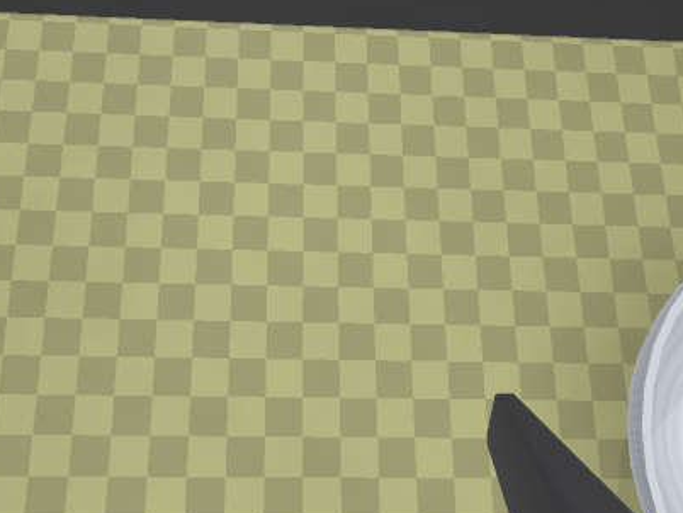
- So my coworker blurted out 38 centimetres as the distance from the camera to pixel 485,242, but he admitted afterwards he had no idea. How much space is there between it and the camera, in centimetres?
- 28 centimetres.
